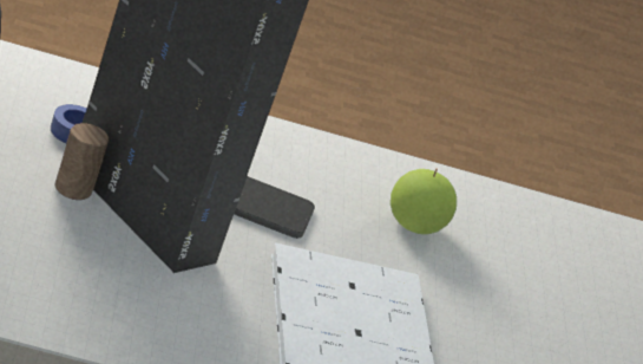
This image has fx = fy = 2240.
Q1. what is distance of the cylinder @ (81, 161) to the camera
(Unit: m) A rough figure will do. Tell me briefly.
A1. The distance between the lens and the cylinder @ (81, 161) is 2.2 metres.

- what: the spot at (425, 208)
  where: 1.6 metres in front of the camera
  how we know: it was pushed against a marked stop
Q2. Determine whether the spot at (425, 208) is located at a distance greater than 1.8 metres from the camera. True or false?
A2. false

